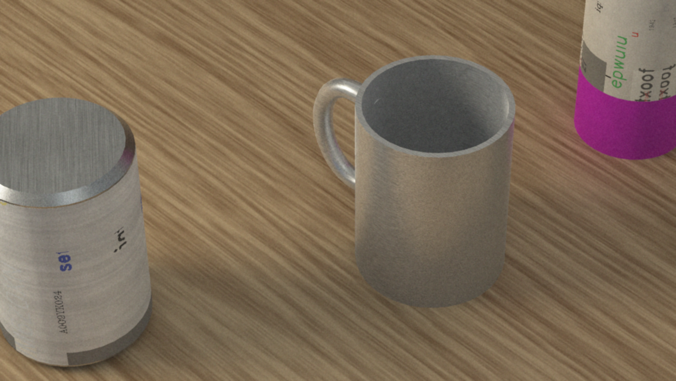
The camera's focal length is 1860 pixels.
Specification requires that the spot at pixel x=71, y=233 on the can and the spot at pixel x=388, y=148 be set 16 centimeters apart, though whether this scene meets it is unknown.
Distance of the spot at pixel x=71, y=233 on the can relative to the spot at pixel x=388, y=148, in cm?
14.8
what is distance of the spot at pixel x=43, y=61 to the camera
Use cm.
105.1
